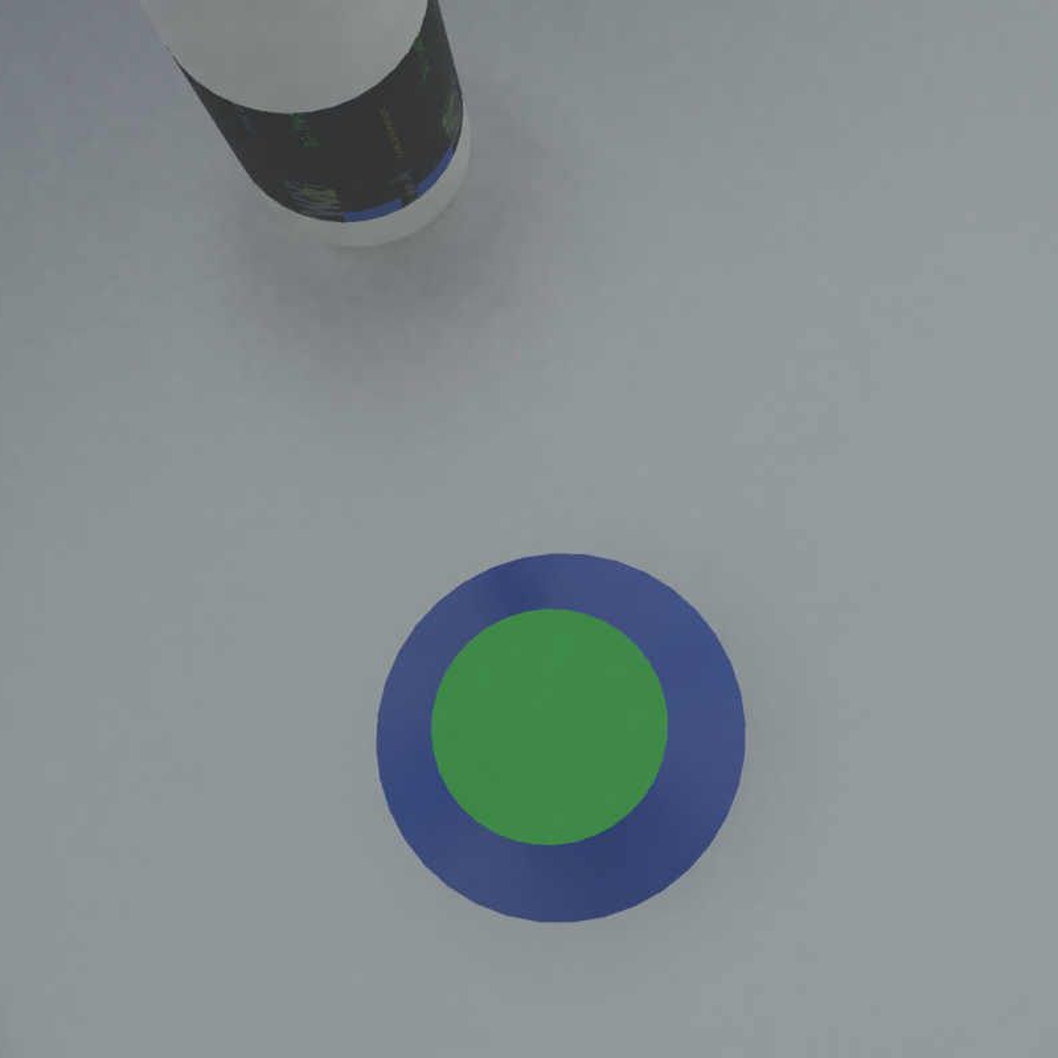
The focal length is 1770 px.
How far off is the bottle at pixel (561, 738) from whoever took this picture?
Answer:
About 225 millimeters.
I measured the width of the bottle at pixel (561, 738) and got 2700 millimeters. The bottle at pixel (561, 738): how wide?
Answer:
About 53 millimeters, going by the photo. Is 2700 millimeters a typo?
